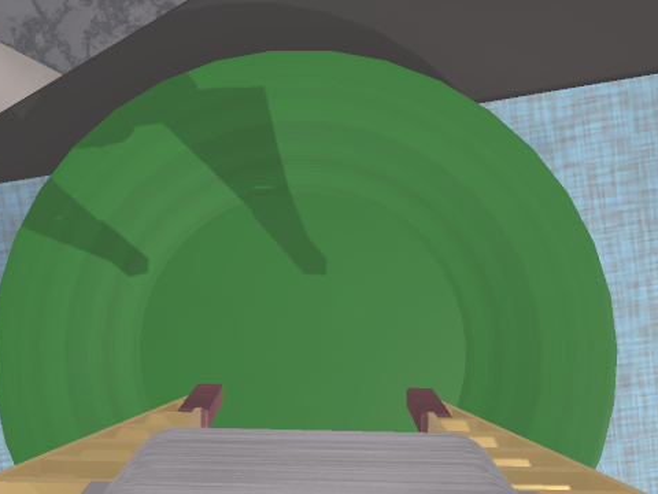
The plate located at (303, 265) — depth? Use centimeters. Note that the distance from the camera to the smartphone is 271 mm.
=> Approx. 20.7 centimeters.
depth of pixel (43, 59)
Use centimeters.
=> Approx. 84.6 centimeters.
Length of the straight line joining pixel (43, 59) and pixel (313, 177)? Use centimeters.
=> Approx. 88.1 centimeters.
